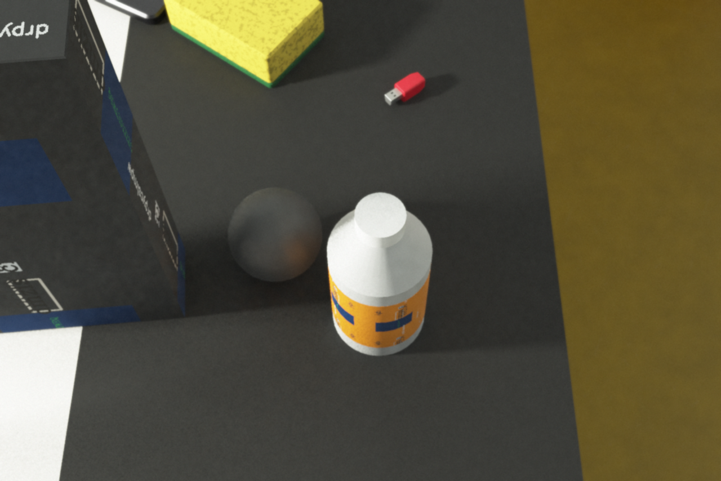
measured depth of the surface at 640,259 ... 60.8 inches.
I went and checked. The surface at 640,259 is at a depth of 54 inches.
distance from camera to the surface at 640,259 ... 54 inches.
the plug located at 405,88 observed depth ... 25.2 inches.
